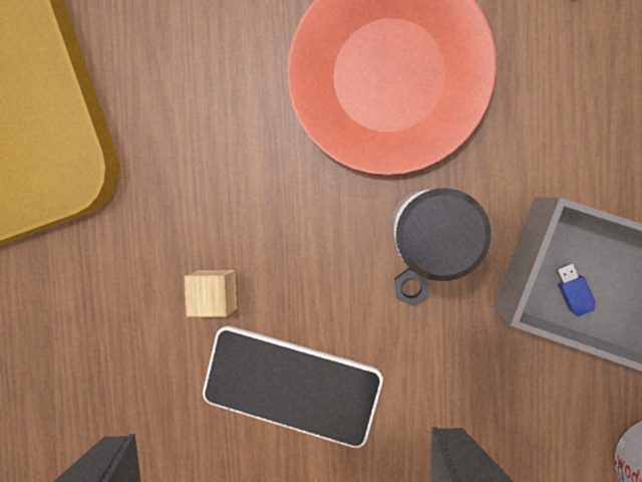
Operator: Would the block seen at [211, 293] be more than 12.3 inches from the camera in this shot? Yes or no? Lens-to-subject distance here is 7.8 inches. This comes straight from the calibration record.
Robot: No.
